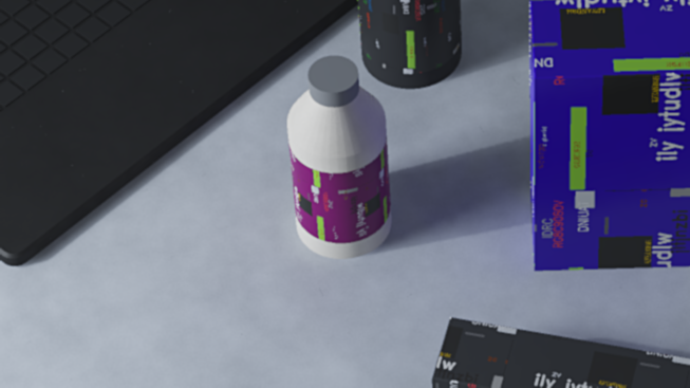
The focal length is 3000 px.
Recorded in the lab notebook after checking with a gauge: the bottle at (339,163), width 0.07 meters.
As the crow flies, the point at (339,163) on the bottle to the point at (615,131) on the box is 0.2 meters.
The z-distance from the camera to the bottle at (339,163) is 2.17 meters.
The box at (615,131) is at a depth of 2.12 meters.
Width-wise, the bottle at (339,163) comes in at 0.07 meters.
